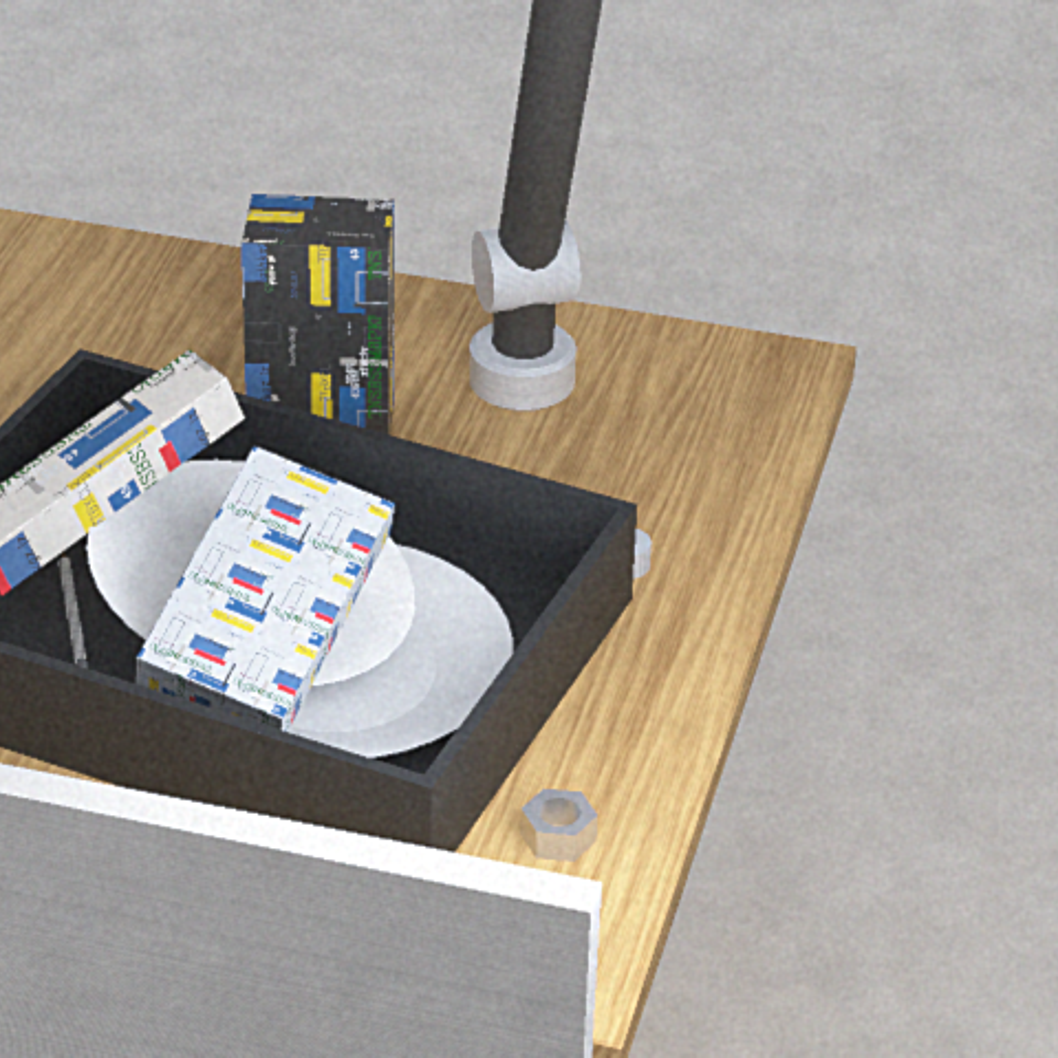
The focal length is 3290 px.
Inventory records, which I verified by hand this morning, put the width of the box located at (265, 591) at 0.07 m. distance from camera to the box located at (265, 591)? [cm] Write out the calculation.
True size = 7.0 cm (given)
Edge pixels: (192, 555), (338, 631)
Size in the image = sqrt((338 - 192)**2 + (631 - 555)**2) = 165 px
Depth = focal length * true size / size in the image = 3290 * 7.0 / 165 = 139.6 cm
